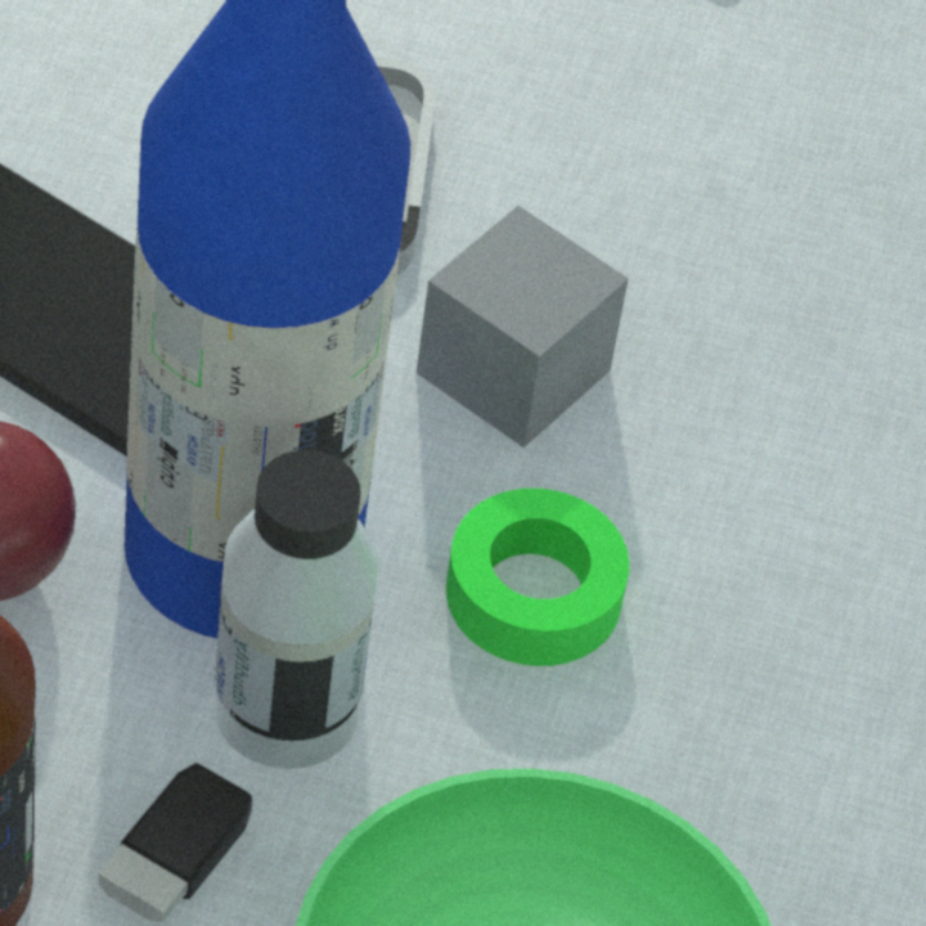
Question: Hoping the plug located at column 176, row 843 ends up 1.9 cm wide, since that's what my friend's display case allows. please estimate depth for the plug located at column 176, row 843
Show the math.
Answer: Real size ~ 2.6 cm
Opposite edges: (142, 815), (211, 870)
Size in pixels = sqrt((211 - 142)**2 + (870 - 815)**2) = 88 px
Focal length ~ 3690 px
Depth = focal length * real size / size in pixels = 3690 * 2.6 / 88 = 109.0 cm
